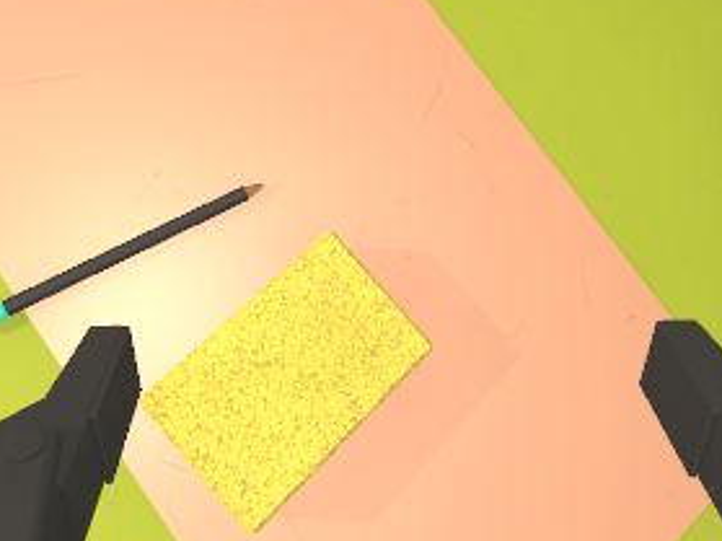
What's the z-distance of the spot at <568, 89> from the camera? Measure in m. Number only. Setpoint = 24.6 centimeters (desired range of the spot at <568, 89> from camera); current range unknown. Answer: 0.364
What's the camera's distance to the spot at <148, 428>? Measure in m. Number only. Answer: 0.287
